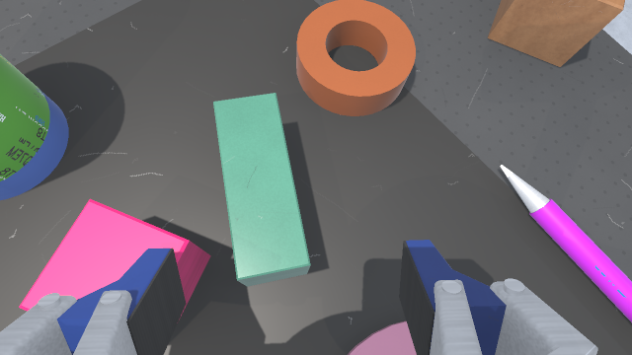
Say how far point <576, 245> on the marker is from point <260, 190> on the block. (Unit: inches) ~5.7 in
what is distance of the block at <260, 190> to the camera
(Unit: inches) ~5.5 in
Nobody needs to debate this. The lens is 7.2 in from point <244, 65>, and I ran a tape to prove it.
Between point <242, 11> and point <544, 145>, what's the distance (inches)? ~6.6 in
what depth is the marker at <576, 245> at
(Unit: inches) ~6 in
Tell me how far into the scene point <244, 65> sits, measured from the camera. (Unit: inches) 7.2 in
